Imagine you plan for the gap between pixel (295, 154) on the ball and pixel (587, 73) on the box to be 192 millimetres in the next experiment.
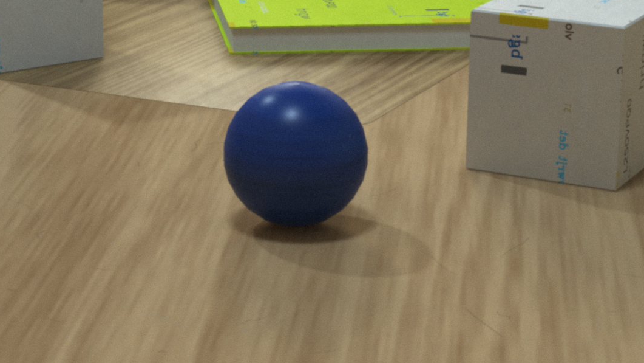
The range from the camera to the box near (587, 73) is 838 millimetres.
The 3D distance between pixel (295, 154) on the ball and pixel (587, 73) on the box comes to 145 millimetres.
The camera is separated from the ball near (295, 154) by 764 millimetres.
